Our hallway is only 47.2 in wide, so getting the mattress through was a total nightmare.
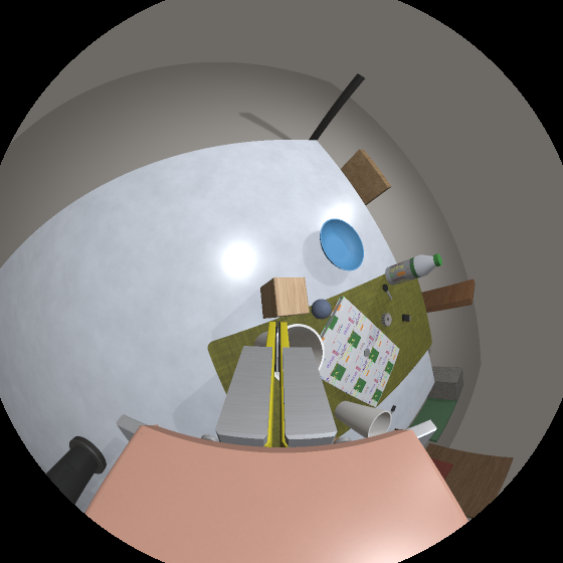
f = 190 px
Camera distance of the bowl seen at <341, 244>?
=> ~17 in
